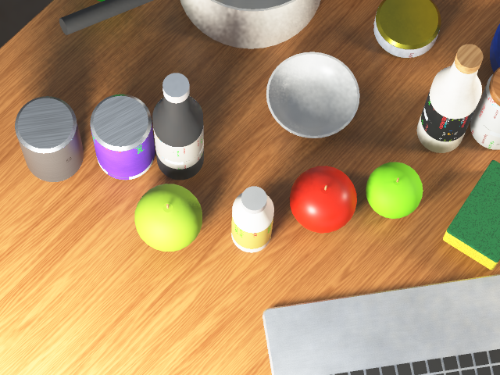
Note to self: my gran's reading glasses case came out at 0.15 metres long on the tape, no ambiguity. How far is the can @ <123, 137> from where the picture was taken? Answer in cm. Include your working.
Real span ≈ 7.2 cm
Edge pixels: (93, 140), (152, 133)
Span in pixels = √((152 − 93)² + (140 − 133)²) = 59 px
Focal length ≈ 1460 px
Distance = focal length × real span / span in pixels = 1460 × 7.2 / 59 = 178.2 cm
